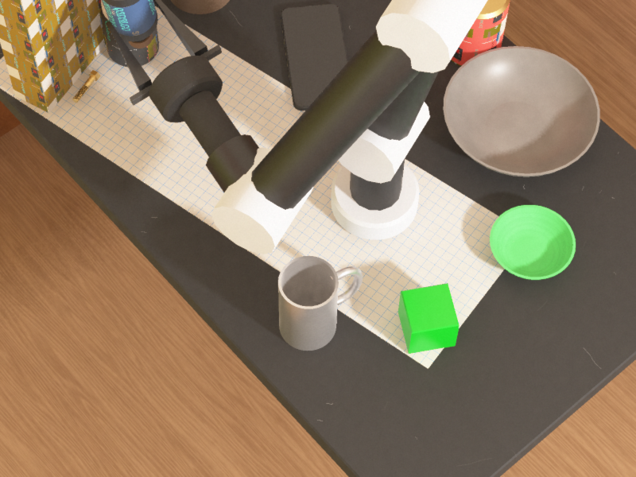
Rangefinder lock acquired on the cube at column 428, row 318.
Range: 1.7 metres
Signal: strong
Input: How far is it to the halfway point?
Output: 0.85 metres
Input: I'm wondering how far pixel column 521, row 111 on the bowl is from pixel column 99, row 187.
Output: ~0.53 metres
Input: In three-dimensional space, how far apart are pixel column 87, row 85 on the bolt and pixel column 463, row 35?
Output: ~0.61 metres
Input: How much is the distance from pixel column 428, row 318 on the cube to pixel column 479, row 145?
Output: ~0.28 metres
